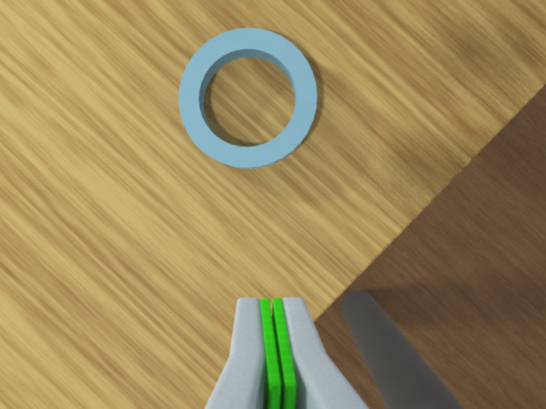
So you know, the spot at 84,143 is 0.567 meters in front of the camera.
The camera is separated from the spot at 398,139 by 0.56 meters.
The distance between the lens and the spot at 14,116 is 0.567 meters.
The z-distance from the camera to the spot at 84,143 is 0.567 meters.
